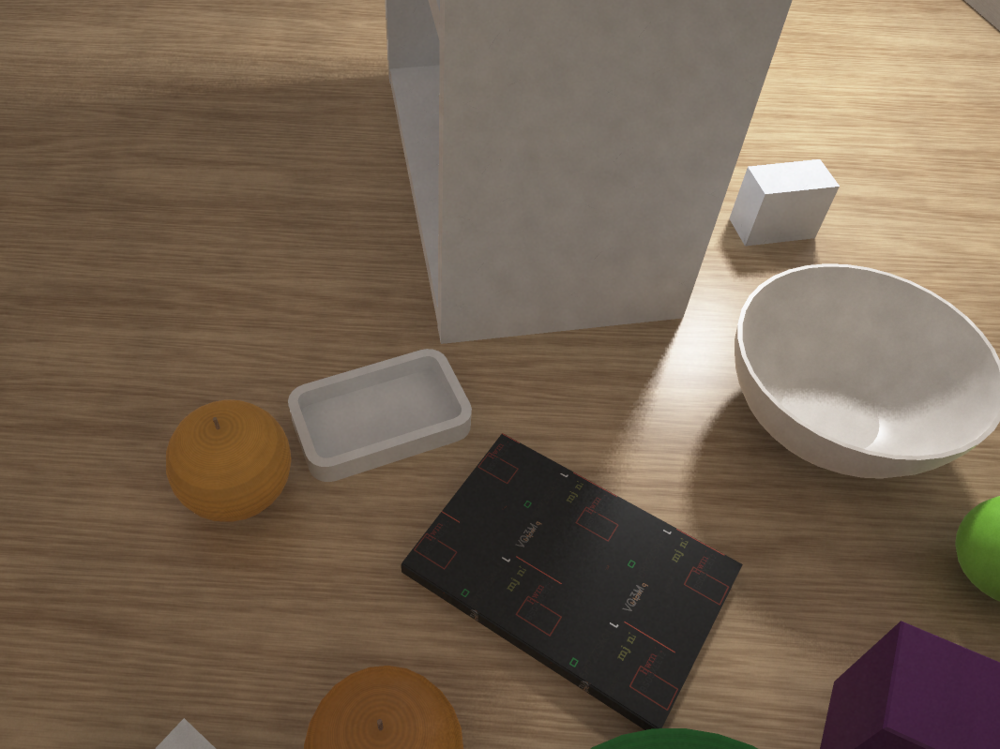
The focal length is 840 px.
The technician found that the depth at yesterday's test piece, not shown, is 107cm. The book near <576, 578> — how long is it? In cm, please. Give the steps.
Depth ~ 53.0 cm
Edges: (443, 509), (699, 650)
Apparent size = sqrt((699 - 443)**2 + (650 - 509)**2) = 292 px
Real size = depth * apparent size / focal length = 53.0 * 292 / 840 = 18.4 cm
